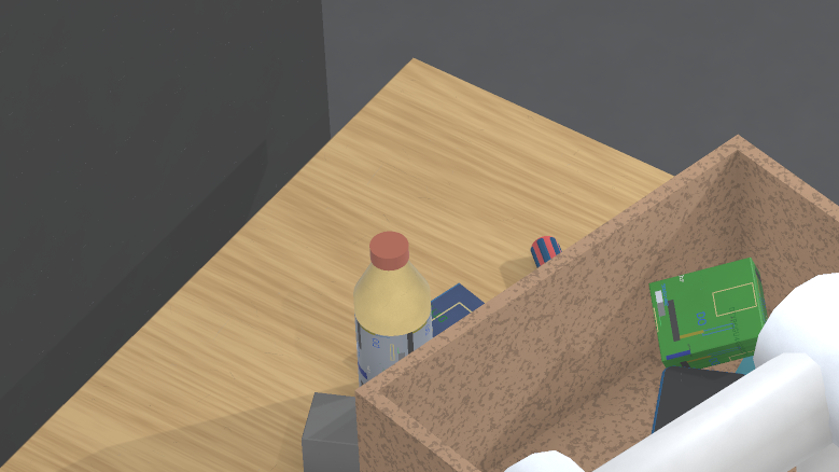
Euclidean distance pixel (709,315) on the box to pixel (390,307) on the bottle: 0.25 meters.
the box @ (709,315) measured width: 0.09 meters.
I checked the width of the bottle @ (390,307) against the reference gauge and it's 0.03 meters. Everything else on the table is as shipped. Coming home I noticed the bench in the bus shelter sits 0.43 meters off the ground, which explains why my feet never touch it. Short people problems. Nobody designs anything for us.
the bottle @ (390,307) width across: 0.03 meters.
